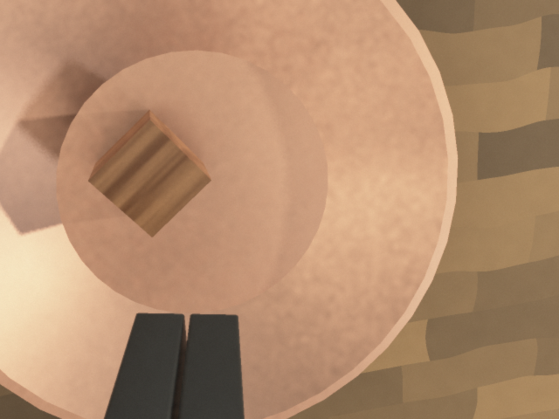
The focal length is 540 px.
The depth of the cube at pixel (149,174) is 135 mm.
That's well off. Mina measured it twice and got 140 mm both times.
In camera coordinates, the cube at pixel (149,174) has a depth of 140 mm.
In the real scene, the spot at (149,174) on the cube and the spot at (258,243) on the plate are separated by 51 mm, point to point.
